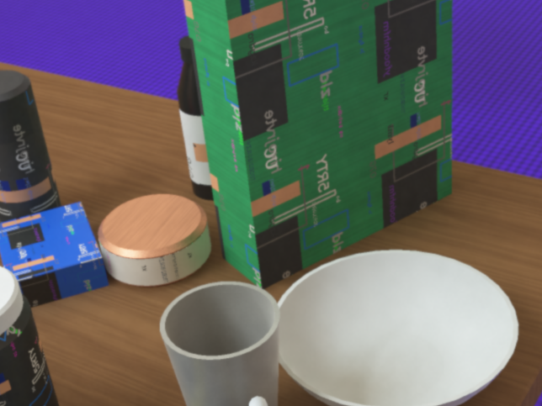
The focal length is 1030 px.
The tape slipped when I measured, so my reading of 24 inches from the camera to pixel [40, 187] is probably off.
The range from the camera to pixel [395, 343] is 28 inches.
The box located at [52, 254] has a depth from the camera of 31 inches.
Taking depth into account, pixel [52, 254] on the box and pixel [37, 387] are 8 inches apart.
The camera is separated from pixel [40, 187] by 33 inches.
